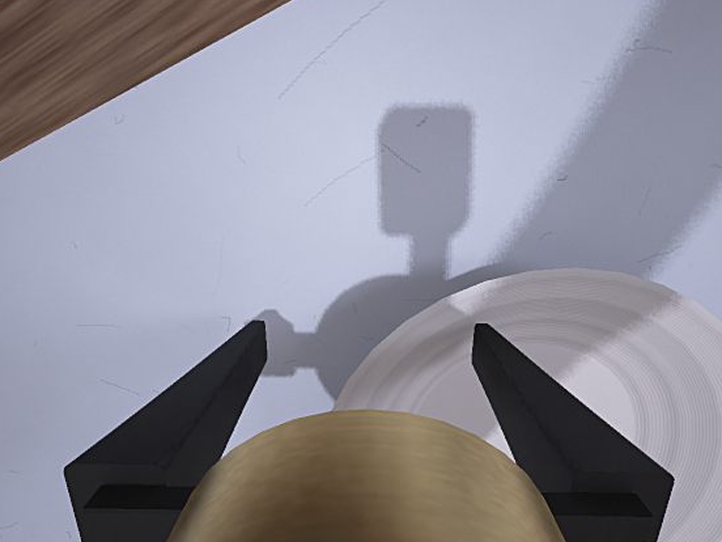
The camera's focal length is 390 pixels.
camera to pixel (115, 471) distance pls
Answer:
77 millimeters
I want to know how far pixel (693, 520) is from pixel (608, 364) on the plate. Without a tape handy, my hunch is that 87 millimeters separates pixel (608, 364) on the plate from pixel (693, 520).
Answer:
80 millimeters
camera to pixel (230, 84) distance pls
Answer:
135 millimeters
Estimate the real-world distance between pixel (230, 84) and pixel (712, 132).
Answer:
174 millimeters
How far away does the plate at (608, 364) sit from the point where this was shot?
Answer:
161 millimeters
